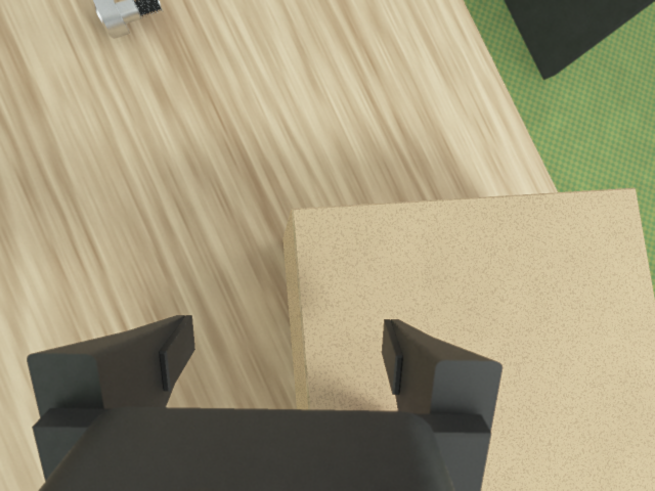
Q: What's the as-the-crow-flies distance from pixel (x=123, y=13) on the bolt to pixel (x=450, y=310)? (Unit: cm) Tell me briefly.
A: Approximately 25.6 cm.
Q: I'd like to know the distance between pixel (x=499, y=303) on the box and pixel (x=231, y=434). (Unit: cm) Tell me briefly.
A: Close to 13.4 cm.
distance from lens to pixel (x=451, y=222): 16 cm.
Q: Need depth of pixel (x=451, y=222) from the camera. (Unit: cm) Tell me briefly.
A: 16 cm from the camera.
